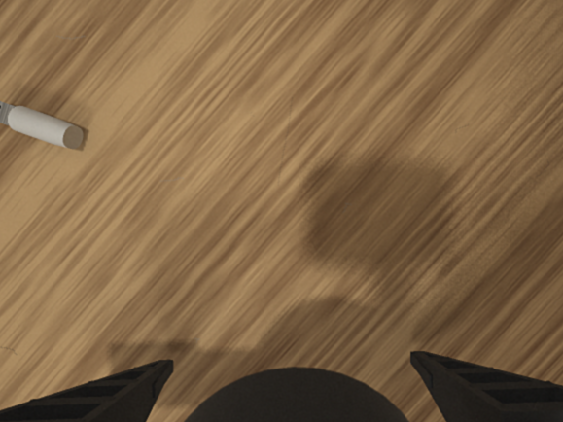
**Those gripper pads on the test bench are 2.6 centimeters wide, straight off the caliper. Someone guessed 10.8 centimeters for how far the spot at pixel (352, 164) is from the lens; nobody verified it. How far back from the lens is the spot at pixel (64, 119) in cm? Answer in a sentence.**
I'd estimate 13.3 centimeters.

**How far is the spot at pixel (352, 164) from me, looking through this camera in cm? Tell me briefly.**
Close to 13.1 centimeters.

